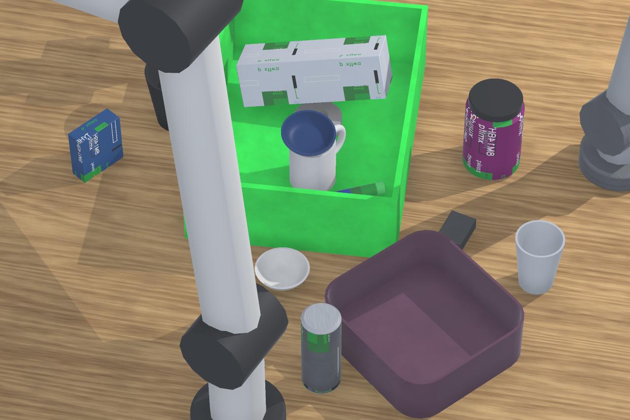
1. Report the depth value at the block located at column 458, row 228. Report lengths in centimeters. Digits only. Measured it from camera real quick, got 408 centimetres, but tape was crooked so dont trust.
317
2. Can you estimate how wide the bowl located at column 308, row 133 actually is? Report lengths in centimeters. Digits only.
8
